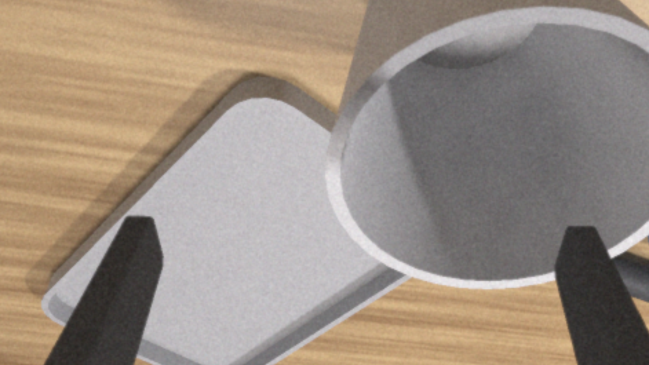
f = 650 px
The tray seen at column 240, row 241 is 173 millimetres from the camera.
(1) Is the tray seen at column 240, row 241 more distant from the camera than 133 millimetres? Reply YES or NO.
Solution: YES
